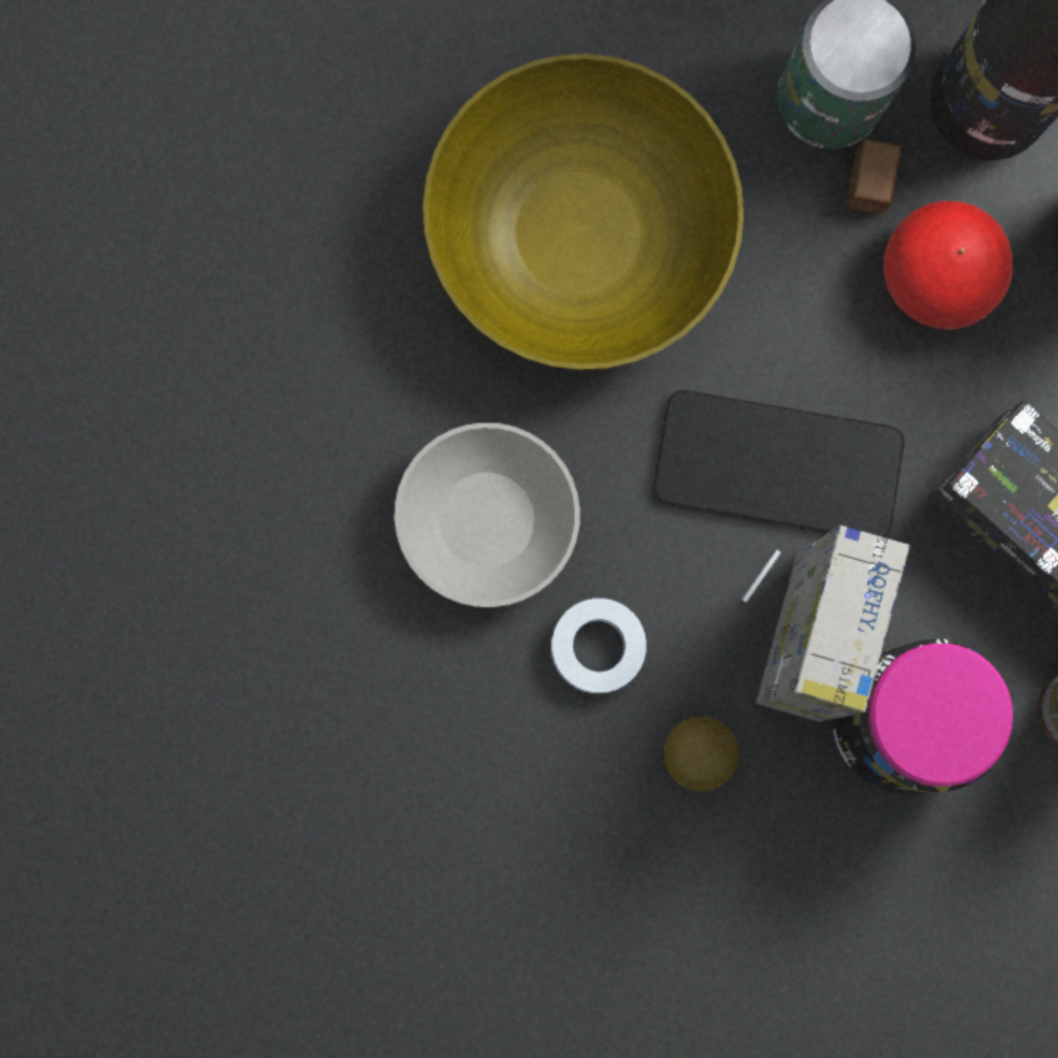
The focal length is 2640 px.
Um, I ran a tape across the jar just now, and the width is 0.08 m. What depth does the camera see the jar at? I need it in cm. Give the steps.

True size ≈ 8.0 cm (given)
Endpoints: (872, 682), (991, 766)
Size in pixels = √((991 - 872)² + (766 - 682)²) = 146 px
Distance from the camera = focal length · true size / size in pixels = 2640 · 8.0 / 146 = 144.7 cm
